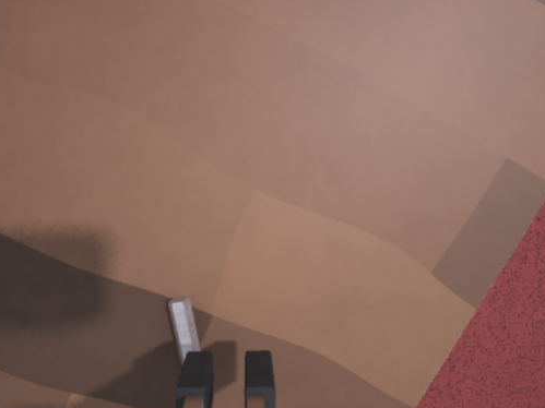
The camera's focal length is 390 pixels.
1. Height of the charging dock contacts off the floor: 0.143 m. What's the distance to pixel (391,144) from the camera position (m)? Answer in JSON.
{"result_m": 0.134}
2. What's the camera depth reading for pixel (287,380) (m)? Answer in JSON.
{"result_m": 0.143}
